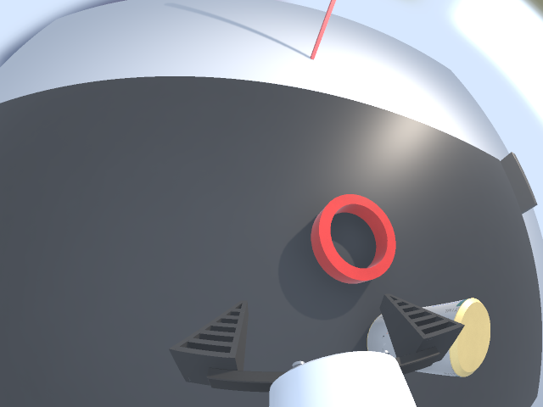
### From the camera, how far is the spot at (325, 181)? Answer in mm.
291mm

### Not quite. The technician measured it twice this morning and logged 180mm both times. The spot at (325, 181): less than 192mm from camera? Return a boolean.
true

